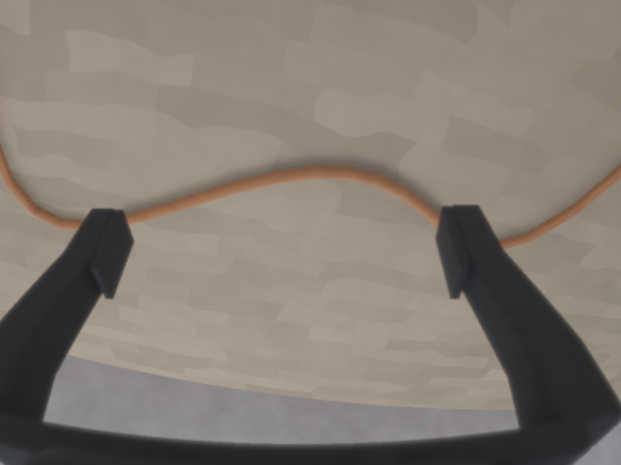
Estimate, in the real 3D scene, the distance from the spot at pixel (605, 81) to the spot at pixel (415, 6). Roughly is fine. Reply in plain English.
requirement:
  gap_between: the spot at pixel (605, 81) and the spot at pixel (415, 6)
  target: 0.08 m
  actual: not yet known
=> The 3D distance between the spot at pixel (605, 81) and the spot at pixel (415, 6) comes to 0.09 m.
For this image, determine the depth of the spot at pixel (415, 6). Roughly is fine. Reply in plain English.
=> In camera coordinates, the spot at pixel (415, 6) has a depth of 0.15 m.
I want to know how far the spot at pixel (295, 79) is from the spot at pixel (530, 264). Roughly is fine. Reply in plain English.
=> A string stretched from the spot at pixel (295, 79) to the spot at pixel (530, 264) would measure 0.17 m.
